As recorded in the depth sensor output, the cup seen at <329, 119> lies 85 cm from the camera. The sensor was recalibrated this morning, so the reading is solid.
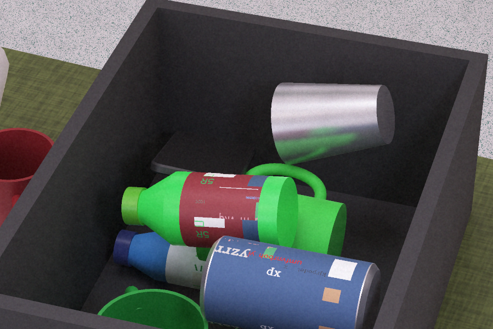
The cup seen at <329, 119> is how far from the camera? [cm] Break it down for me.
Distance = 85.0 cm (given)
Answer: 85.0 cm
